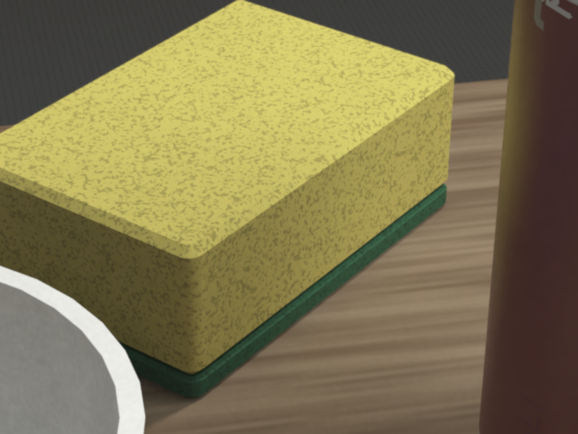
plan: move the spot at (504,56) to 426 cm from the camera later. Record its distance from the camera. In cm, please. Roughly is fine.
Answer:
~207 cm
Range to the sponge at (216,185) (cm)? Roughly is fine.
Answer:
~40 cm
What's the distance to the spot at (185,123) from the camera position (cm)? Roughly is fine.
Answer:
~42 cm
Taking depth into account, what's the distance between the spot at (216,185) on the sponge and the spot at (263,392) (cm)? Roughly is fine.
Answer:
~5 cm
